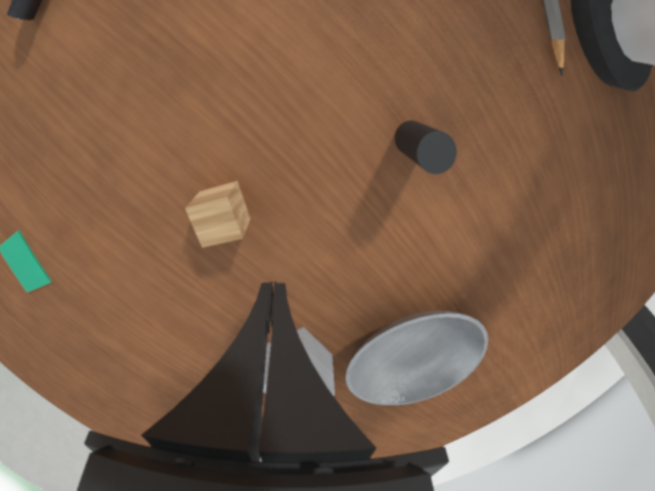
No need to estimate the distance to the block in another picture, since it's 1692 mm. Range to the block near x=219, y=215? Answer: 134 mm
